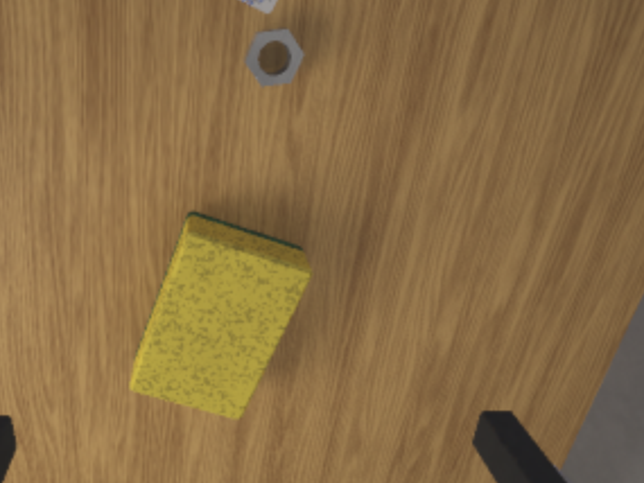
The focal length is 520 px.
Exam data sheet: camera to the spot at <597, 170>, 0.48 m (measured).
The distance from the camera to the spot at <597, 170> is 0.48 m.
